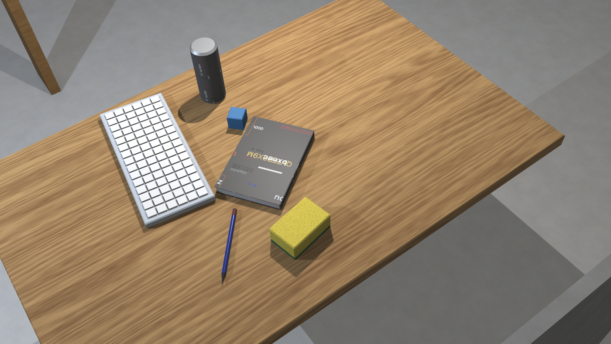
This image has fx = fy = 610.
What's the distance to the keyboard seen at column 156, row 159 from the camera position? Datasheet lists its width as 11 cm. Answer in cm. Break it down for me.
Real size ≈ 11.0 cm (given)
Endpoints: (123, 171), (187, 144)
Apparent size = √((187 - 123)² + (171 - 144)²) = 69 px
Distance from the camera = focal length · real size / apparent size = 610 · 11.0 / 69 = 97.2 cm
